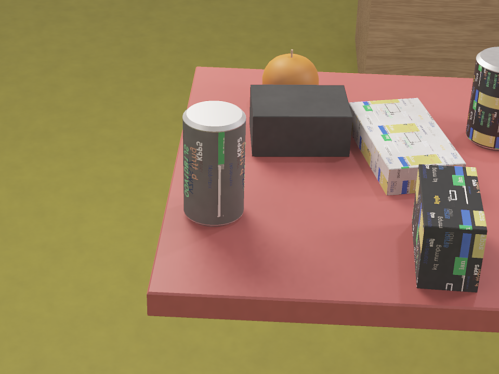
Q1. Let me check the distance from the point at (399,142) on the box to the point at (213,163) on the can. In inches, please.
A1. 10.2

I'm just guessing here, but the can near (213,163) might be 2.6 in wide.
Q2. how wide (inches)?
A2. 2.5

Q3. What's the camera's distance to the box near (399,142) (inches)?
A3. 49.6

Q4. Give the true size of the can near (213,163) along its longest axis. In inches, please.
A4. 5.3

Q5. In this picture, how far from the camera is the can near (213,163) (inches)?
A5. 43.8

